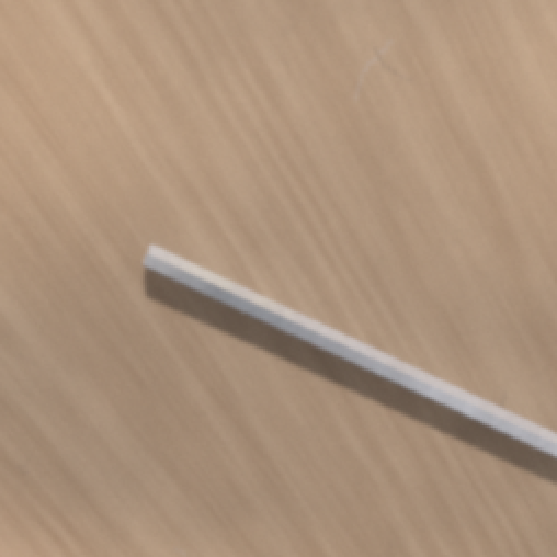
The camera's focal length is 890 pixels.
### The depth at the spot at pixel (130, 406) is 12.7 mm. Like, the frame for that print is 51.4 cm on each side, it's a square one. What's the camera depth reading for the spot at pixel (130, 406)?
I think there's been a mix-up: it looks like 12.7 cm, not 12.7 mm.

